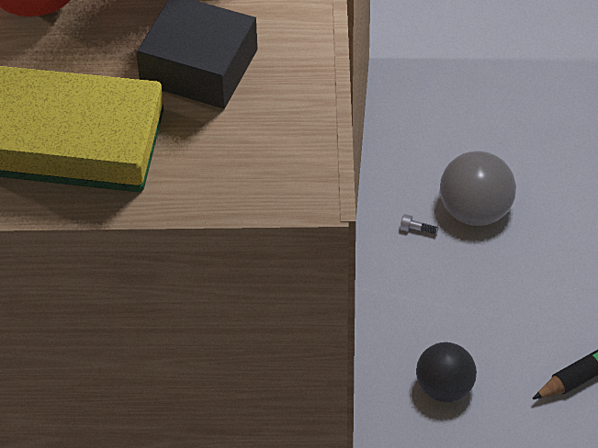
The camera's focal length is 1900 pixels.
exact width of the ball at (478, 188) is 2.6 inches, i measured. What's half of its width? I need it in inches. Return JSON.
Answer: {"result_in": 1.3}
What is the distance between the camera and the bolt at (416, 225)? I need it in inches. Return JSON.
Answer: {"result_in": 68.1}
